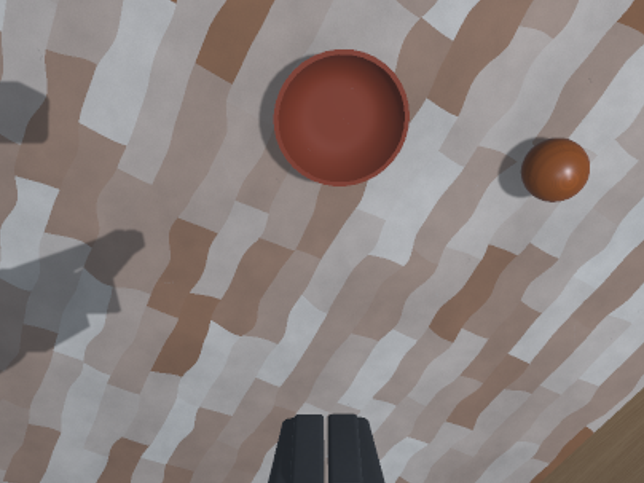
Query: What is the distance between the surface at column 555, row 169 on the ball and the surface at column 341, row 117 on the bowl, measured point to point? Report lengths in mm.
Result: 141 mm
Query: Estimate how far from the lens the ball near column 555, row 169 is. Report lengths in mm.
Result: 326 mm
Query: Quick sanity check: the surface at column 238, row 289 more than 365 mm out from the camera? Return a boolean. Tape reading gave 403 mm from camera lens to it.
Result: True
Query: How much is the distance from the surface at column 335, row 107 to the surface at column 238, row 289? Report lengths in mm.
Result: 160 mm
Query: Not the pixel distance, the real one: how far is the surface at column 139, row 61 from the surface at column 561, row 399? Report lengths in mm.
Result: 455 mm
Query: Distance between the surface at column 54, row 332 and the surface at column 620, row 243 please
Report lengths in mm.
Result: 457 mm
